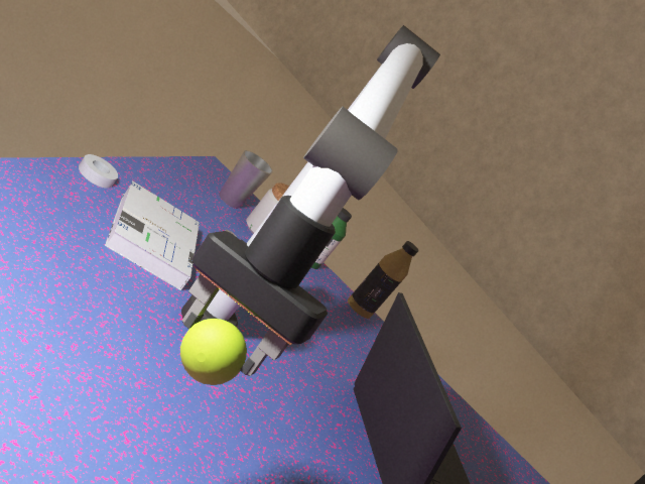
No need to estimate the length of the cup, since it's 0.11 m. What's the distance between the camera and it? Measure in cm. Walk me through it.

True size = 11.0 cm, as given
Edge pixels: (223, 198), (261, 158)
Size in the image = √((261 − 223)² + (198 − 158)²) = 55 px
Focal length ≈ 920 px
Depth = focal length × true size / size in the image = 920 × 11.0 / 55 = 184.0 cm
